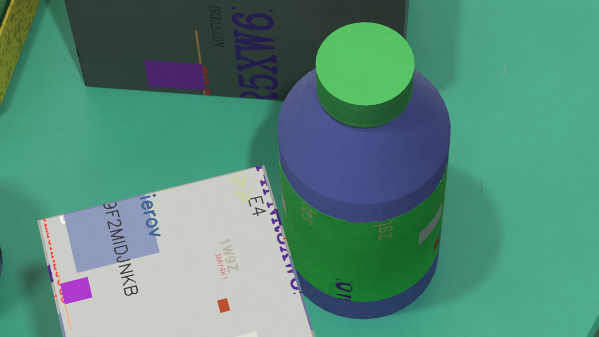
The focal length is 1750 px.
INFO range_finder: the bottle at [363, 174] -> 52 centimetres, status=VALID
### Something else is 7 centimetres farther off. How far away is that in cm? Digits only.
59

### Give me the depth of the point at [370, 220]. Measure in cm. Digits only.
53.4

